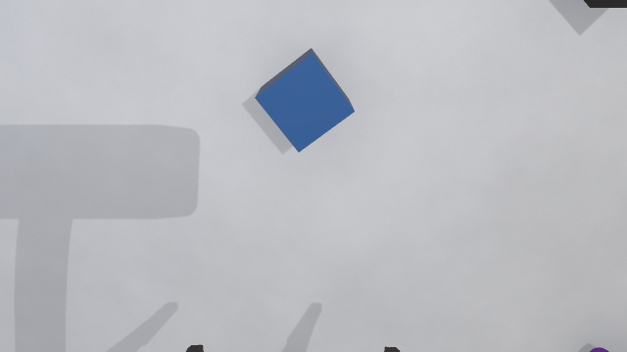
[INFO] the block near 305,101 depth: 8.1 inches
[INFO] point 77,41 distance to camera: 8.9 inches
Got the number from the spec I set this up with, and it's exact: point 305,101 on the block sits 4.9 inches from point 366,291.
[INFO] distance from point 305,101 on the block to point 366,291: 4.9 inches
